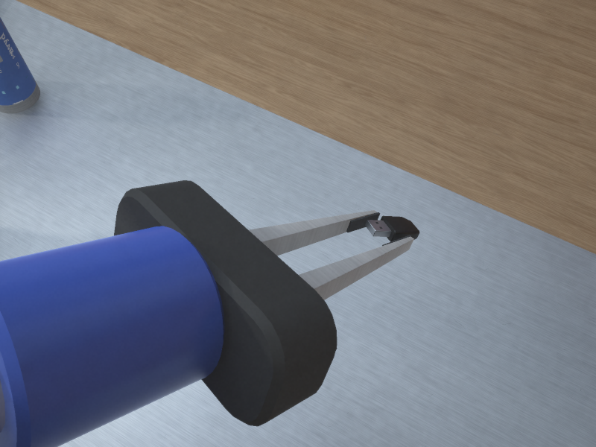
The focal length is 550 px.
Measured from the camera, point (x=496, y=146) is 145.9 cm away.
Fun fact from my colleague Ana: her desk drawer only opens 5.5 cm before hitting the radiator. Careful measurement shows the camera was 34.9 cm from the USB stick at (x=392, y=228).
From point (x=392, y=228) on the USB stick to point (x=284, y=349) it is 16.4 cm.
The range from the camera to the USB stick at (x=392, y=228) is 34.9 cm.
